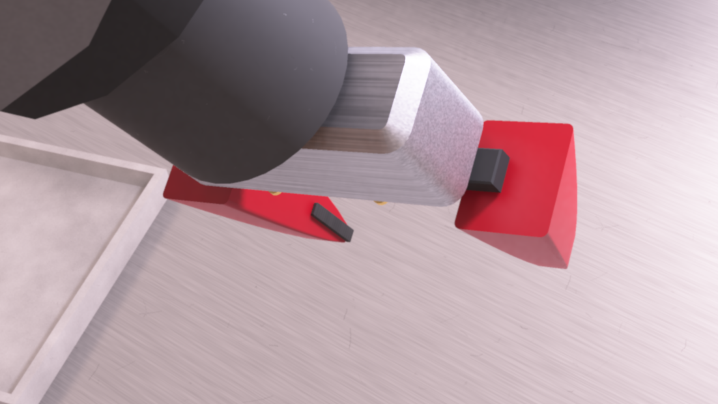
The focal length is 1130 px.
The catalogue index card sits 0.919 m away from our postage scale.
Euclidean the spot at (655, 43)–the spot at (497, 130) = 0.599 m
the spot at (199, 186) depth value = 0.328 m
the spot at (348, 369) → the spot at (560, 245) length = 0.408 m
